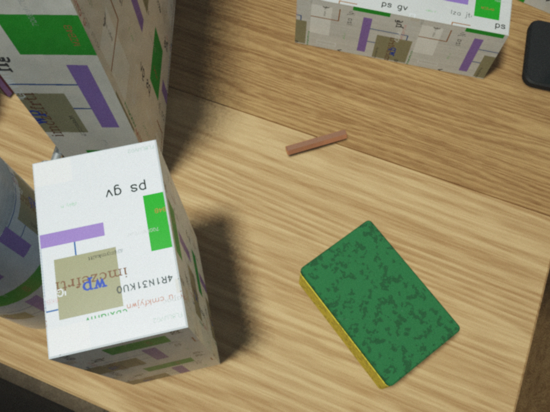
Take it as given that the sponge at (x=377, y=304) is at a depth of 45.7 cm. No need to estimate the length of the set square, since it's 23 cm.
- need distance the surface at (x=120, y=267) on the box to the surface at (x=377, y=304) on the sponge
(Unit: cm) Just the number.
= 22.2
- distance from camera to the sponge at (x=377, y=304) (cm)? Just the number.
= 45.7
